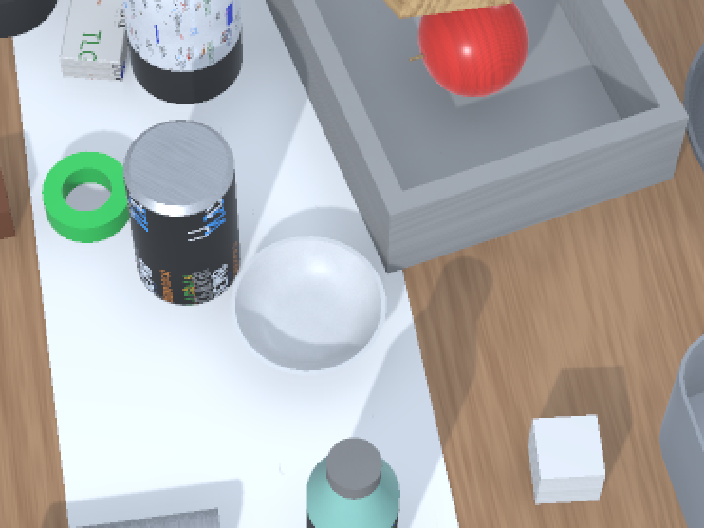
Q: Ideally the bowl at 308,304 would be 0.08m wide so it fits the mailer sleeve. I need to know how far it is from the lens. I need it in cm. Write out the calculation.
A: Real size ≈ 9.3 cm
Endpoints: (256, 357), (359, 254)
Size in the image = √((359 - 256)² + (357 - 254)²) = 146 px
Focal length ≈ 2160 px
Depth = focal length × real size / size in the image = 2160 × 9.3 / 146 = 137.6 cm
